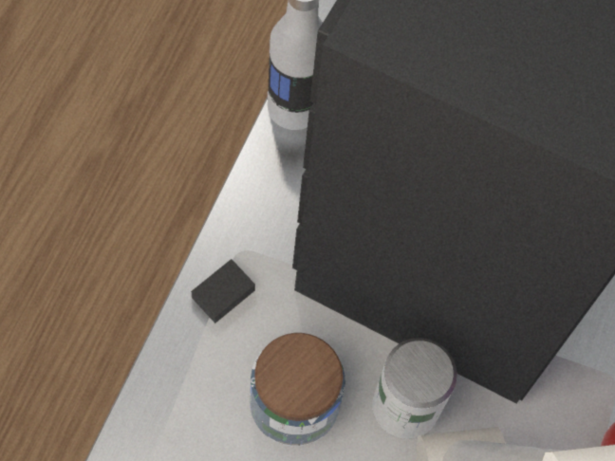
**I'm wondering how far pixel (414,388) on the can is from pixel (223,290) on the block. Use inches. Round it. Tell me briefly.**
About 9 inches apart.

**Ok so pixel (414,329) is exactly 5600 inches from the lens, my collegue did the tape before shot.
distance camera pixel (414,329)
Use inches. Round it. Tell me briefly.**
It looks closer to 50 inches, so I'd double-check that 5600 inches.

